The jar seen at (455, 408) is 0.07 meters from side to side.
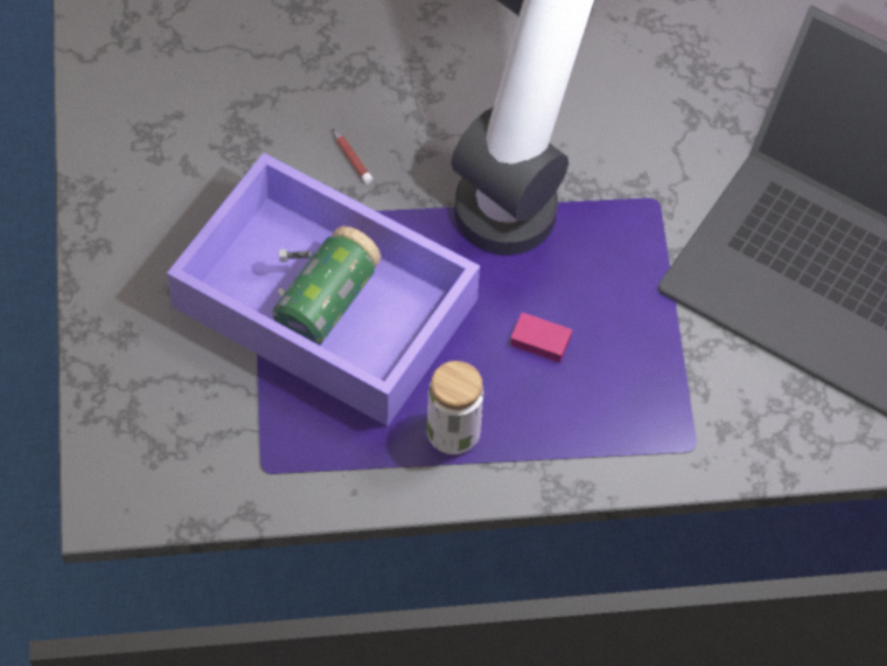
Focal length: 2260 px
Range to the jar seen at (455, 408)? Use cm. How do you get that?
Real size = 7.0 cm, as given
Opposite edges: (428, 407), (481, 407)
Size in the image = 481 - 428 = 53 px
Distance from the camera = focal length * real size / size in the image = 2260 * 7.0 / 53 = 298.5 cm
